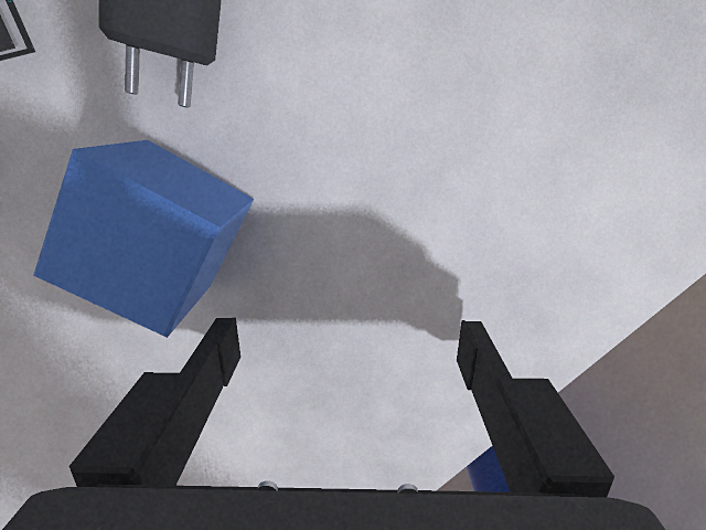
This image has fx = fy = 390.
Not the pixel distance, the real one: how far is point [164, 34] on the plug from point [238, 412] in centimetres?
~17.6 cm
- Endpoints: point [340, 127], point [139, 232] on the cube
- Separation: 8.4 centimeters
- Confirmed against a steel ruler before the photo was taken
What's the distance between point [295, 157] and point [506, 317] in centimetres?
~12.4 cm
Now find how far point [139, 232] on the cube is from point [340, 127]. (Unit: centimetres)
8.4 cm
